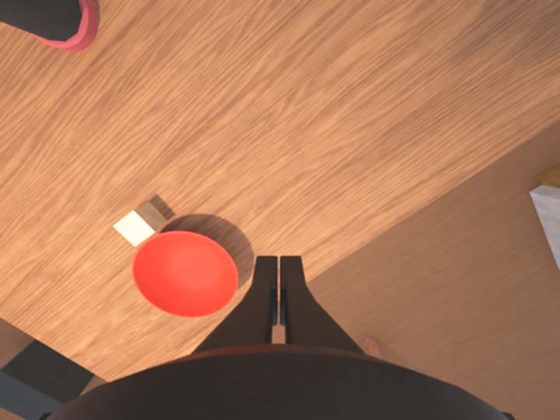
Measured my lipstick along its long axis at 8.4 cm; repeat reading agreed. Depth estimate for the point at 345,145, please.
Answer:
36.2 cm
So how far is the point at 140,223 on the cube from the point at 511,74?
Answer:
61.7 cm
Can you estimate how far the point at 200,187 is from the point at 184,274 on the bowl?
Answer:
18.3 cm
